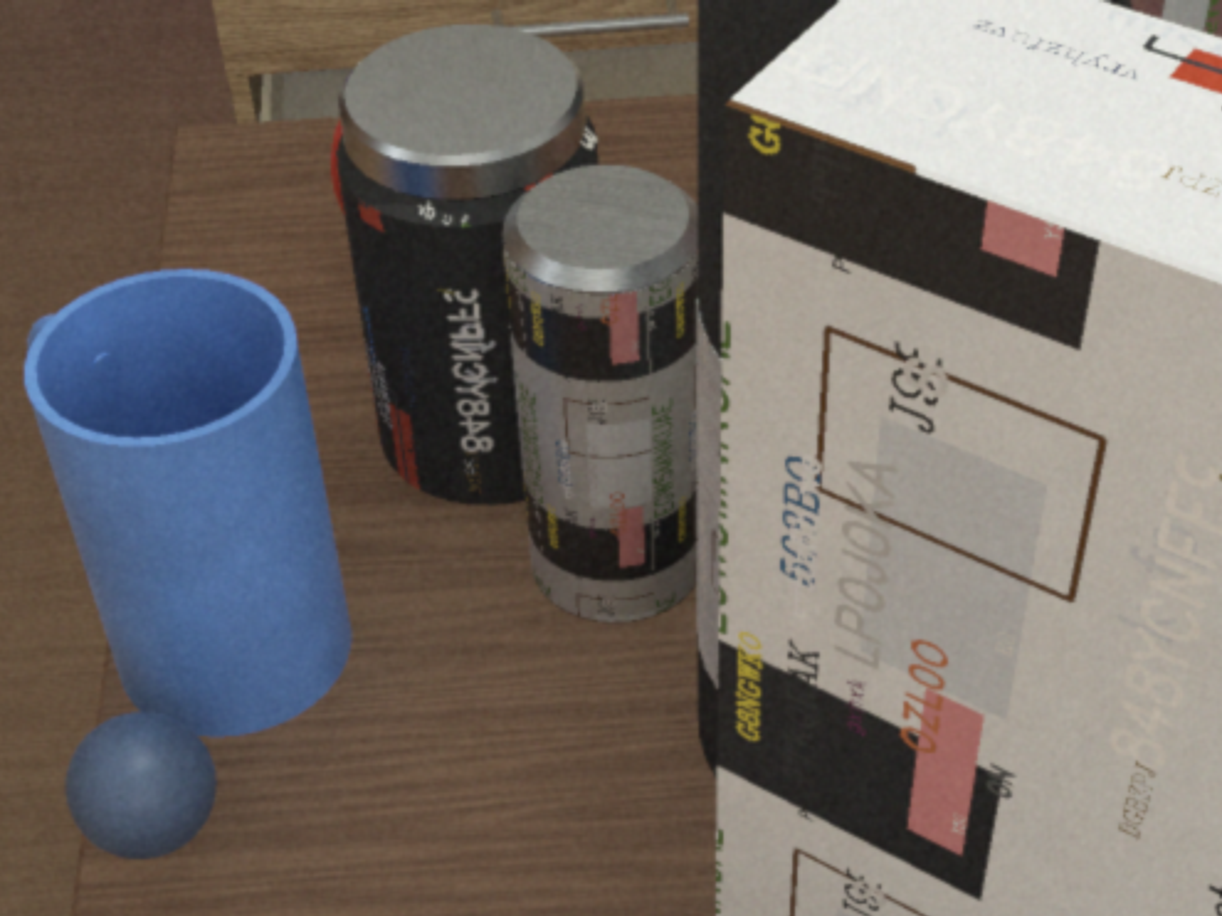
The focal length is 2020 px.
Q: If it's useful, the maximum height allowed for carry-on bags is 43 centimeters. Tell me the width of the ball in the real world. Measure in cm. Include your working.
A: Distance ≈ 53.8 cm
Opposite edges: (67, 785), (216, 785)
Apparent size = 216 - 67 = 149 px
Physical size = distance · apparent size / focal length = 53.8 · 149 / 2020 = 4.0 cm
